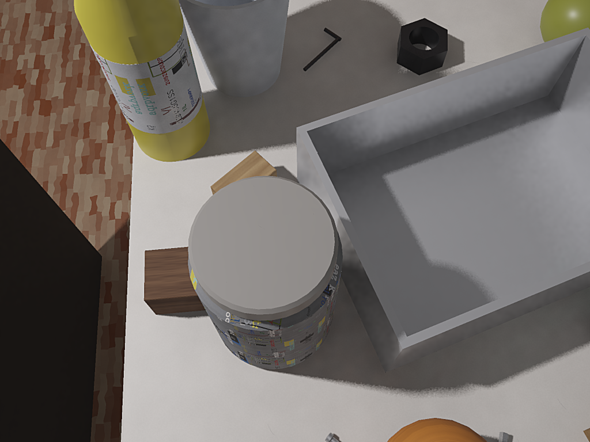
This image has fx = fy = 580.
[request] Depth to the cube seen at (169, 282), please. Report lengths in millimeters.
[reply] 375 mm
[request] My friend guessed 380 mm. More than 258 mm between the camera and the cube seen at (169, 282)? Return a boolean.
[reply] true
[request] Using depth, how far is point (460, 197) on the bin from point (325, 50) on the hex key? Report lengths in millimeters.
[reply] 172 mm
